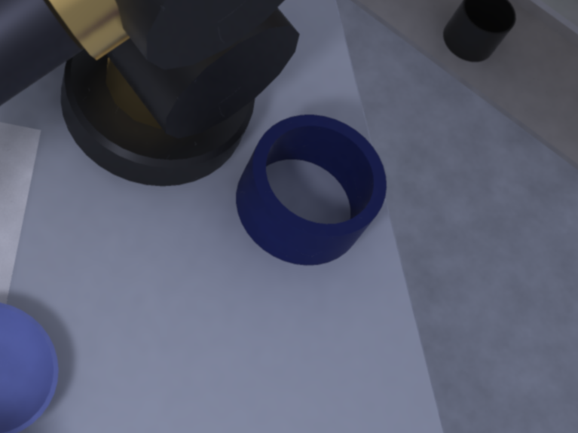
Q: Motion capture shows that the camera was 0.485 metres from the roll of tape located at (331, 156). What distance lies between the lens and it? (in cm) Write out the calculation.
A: Distance = 48.5 cm (from the question)
So the depth is 48.5 cm.
